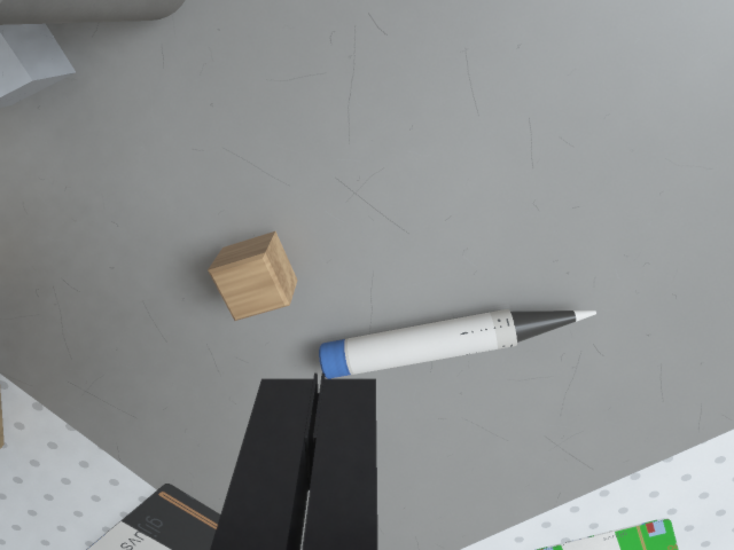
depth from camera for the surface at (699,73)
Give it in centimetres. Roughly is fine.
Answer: 17
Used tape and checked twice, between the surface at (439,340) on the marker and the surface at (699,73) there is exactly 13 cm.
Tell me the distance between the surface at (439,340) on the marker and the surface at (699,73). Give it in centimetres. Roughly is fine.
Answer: 13
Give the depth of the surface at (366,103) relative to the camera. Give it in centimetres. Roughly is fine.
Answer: 18
